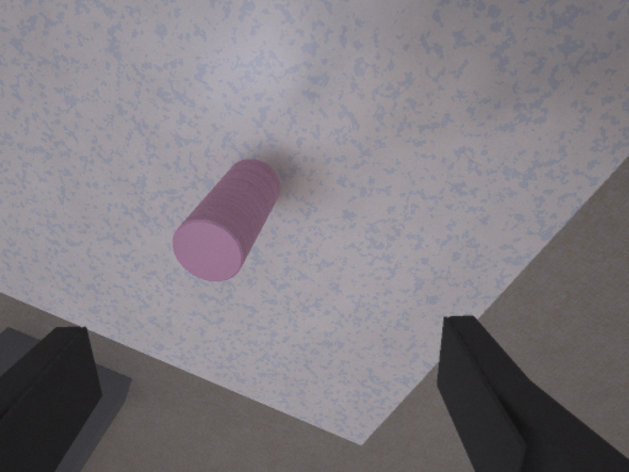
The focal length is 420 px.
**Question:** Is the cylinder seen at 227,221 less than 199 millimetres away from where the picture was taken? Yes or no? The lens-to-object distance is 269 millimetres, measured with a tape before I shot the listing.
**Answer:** No.

